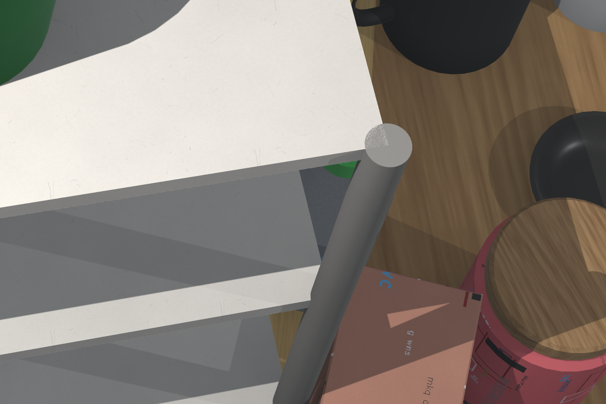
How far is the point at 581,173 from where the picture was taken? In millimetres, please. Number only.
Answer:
1074
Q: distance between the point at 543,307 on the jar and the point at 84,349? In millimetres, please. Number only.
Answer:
224
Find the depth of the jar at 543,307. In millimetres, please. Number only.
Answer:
908
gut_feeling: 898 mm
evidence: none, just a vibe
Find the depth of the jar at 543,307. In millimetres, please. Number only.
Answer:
908
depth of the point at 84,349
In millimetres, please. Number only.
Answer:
846
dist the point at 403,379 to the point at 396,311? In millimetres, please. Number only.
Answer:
32
